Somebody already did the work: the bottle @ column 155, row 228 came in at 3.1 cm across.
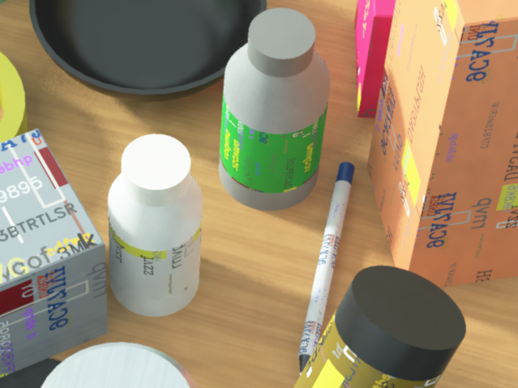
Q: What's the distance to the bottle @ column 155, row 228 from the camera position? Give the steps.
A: Actual size = 3.1 cm (from the question)
Edge pixels: (109, 225), (201, 225)
Size in pixels = 201 - 109 = 92 px
Focal length: about 1850 px
Depth = focal length * actual size / size in pixels = 1850 * 3.1 / 92 = 62.3 cm
